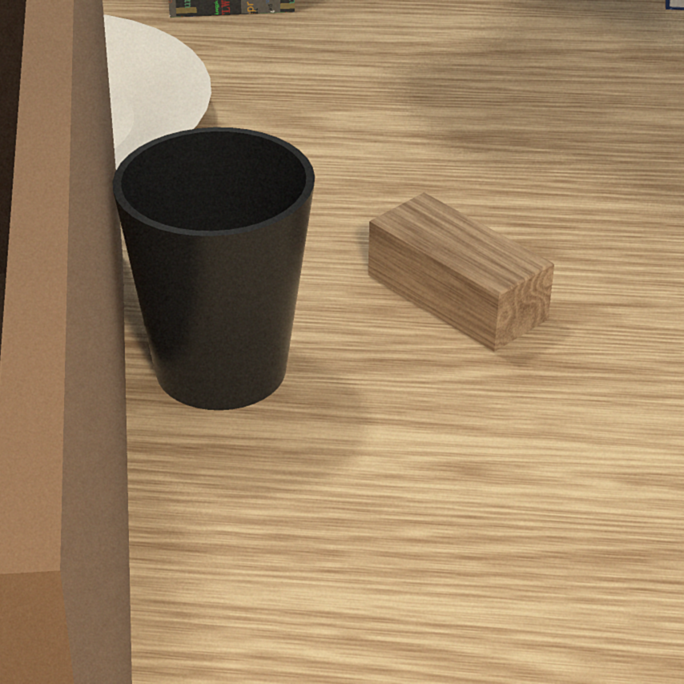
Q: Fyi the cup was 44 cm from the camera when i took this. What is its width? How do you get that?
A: Depth = 44.0 cm, as given
Edges: (128, 254), (298, 280)
Size in the image = sqrt((298 - 128)^2 + (280 - 254)^2) = 172 px
Focal length ≈ 1710 px
Physical size = depth * size in the image / focal length = 44.0 * 172 / 1710 = 4.4 cm
